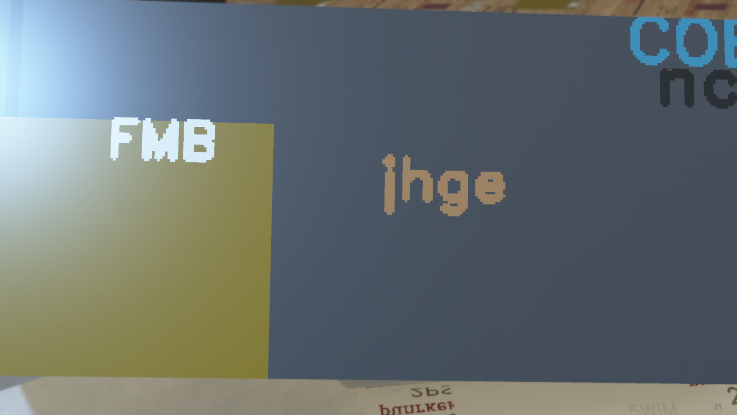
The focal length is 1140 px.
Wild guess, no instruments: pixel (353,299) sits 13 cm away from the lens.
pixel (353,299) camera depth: 17.1 cm
